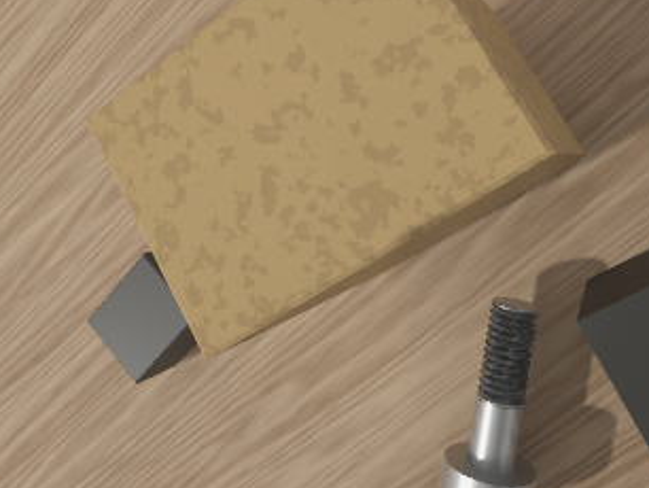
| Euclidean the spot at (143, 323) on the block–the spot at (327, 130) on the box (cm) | 12.5 |
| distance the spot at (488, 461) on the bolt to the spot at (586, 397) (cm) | 3 |
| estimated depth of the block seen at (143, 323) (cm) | 21 |
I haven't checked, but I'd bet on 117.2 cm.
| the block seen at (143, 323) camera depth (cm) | 21 |
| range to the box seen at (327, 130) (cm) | 10.3 |
